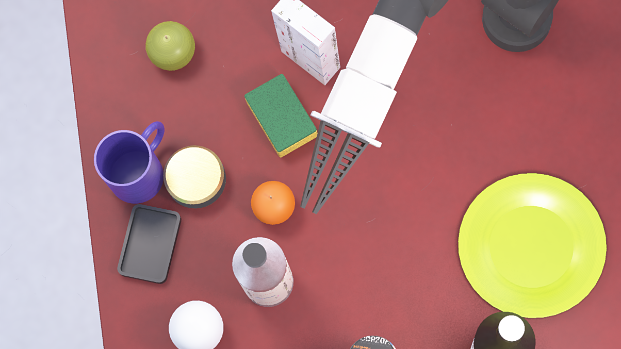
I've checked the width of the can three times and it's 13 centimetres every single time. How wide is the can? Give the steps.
Physical size = 13.0 cm (from the question)
No estimate is needed, so the answer is 13.0 cm.
